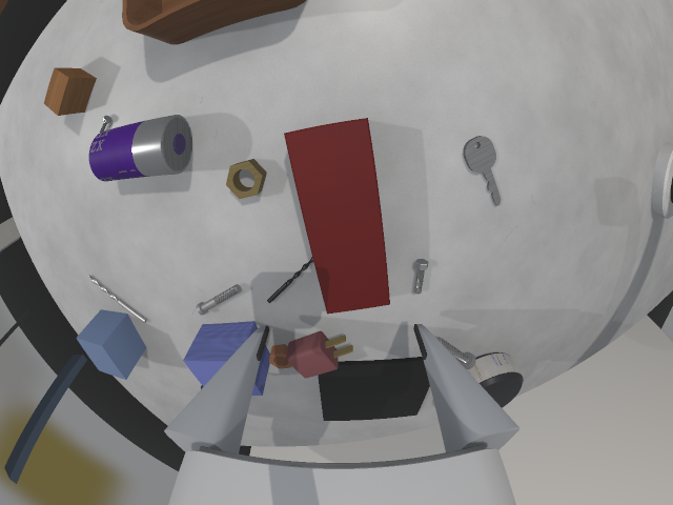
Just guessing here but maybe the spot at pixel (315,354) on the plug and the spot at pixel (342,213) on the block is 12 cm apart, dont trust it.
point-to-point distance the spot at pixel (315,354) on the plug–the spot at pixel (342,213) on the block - 10.6 cm
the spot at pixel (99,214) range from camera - 14.7 cm
